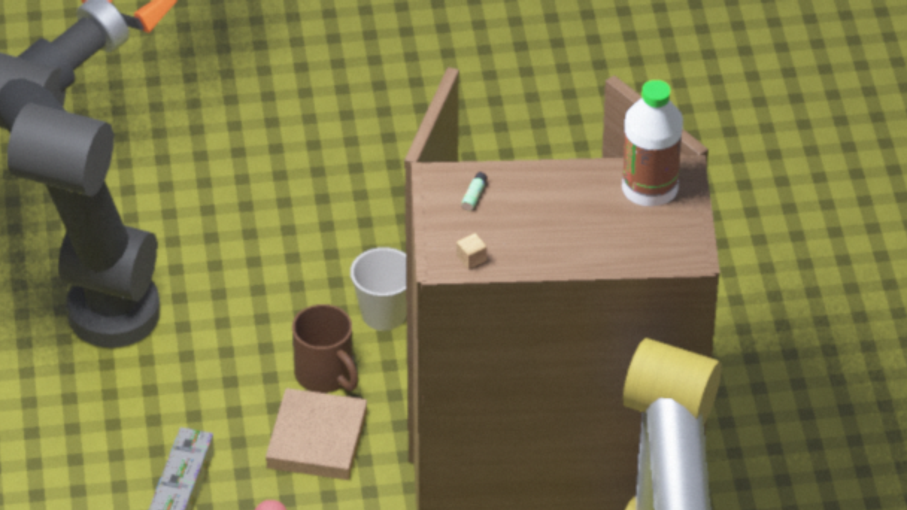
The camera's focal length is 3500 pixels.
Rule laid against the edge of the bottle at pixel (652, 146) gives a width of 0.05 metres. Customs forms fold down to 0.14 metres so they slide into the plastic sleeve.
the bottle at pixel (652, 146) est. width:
0.05 metres
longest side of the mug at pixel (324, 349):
0.09 metres
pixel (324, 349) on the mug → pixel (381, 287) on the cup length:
0.16 metres
